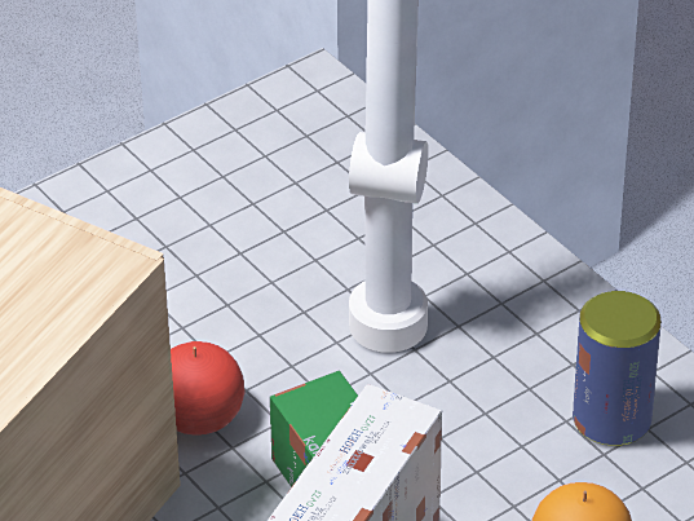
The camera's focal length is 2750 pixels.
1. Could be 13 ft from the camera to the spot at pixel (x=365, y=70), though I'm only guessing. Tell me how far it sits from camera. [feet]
10.4
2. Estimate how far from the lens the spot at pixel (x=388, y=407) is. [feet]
6.6
